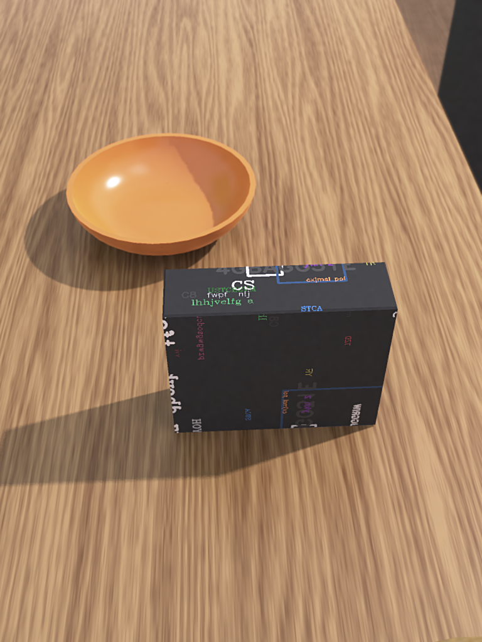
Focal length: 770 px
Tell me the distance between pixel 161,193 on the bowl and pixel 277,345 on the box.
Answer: That's roughly 19.3 centimetres.
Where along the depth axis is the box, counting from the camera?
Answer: 30.5 centimetres from the camera.
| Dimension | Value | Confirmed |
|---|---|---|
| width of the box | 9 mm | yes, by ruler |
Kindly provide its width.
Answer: I think there's been a mix-up: it looks like 9 centimetres, not 9 mm.
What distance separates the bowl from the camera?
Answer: That's 46.5 centimetres.
